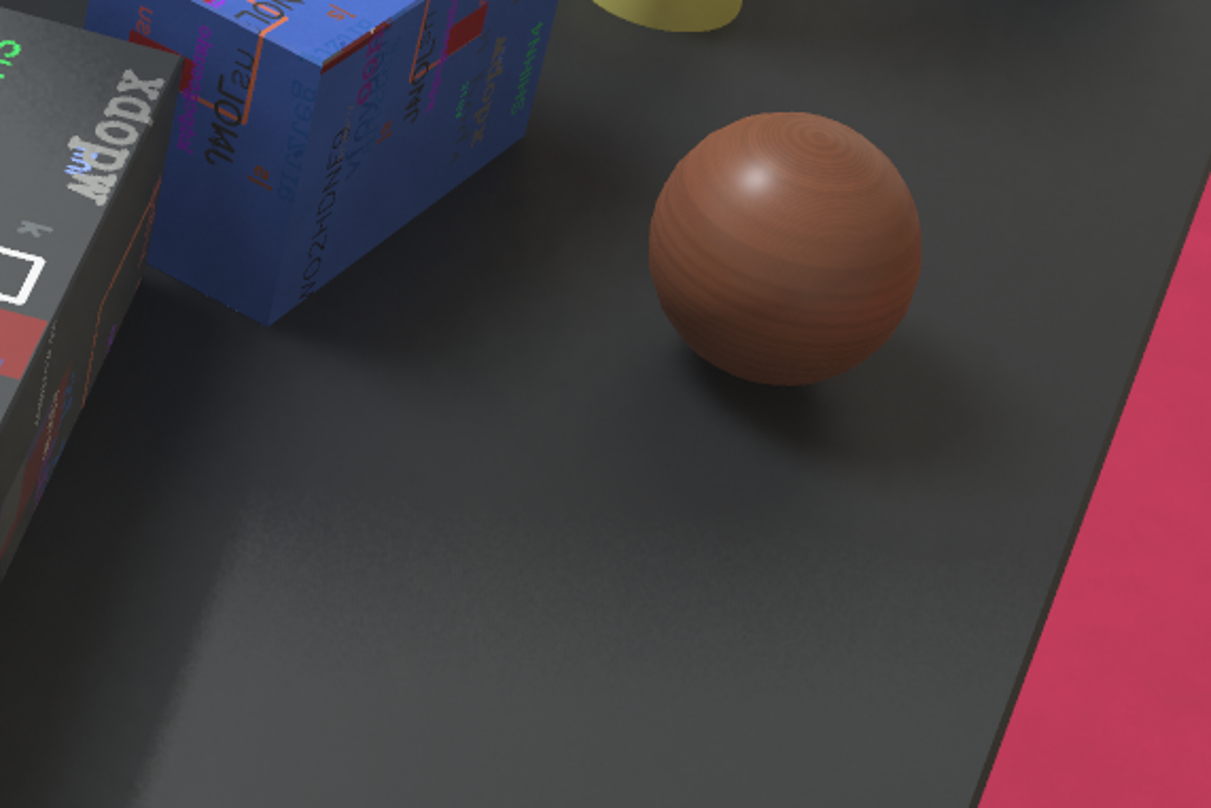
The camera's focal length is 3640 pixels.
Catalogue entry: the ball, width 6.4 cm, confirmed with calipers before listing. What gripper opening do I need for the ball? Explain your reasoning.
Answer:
Actual size = 6.4 cm (from the question)
No estimate is needed, so the answer is 6.4 cm.
